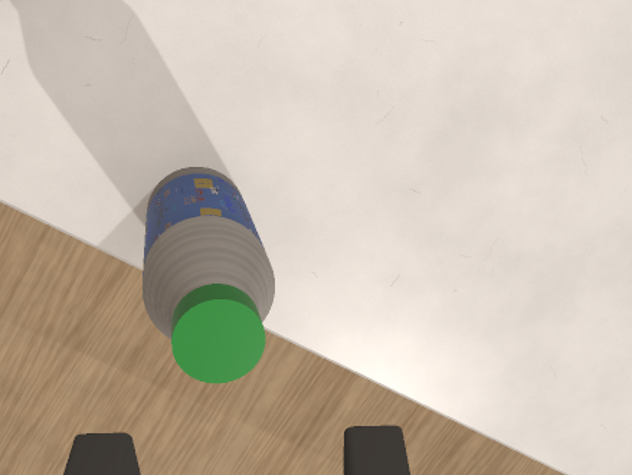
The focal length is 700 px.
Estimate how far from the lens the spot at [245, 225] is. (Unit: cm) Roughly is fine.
The depth is 28cm.
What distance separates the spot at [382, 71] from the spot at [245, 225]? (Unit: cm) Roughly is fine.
About 12cm.
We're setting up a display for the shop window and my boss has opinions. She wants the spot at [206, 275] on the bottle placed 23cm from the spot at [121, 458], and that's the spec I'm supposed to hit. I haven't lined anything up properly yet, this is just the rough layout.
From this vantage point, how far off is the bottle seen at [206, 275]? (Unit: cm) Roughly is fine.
That's 24cm.
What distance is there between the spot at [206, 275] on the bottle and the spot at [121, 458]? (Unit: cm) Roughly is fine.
Approximately 13cm.
